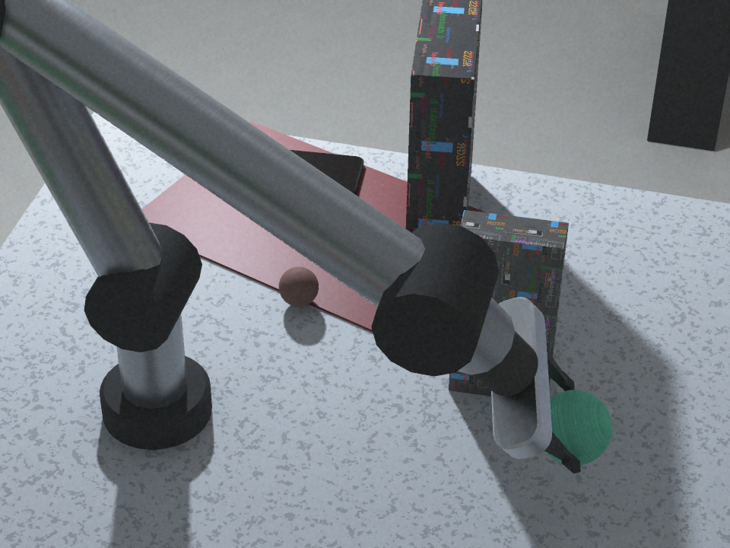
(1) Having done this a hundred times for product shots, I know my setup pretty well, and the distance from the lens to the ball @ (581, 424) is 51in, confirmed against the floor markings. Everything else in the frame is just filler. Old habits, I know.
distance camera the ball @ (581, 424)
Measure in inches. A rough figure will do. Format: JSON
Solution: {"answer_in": 51}
